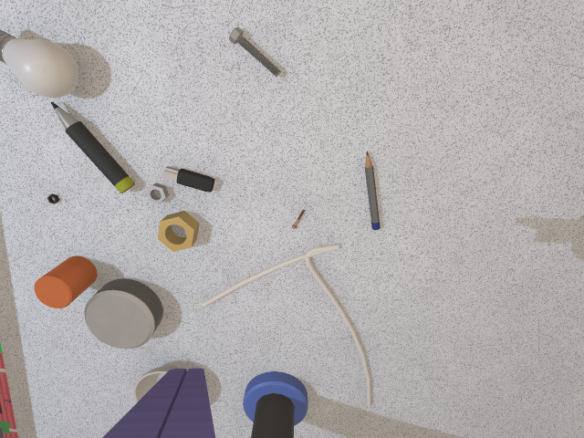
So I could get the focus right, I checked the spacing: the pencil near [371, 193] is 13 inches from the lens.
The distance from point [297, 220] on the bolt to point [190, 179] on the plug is 4.5 inches.
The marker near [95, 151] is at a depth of 12.5 inches.
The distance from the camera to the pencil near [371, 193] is 13 inches.
